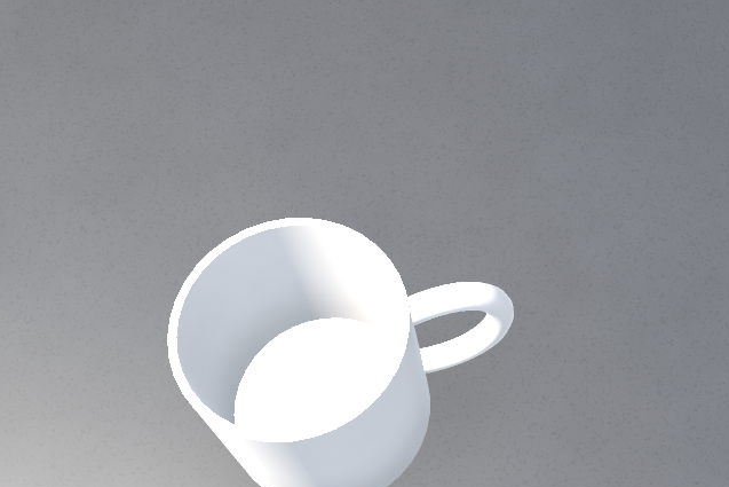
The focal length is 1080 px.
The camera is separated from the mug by 43.6 centimetres.
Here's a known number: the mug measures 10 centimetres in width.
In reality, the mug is 10 centimetres wide.
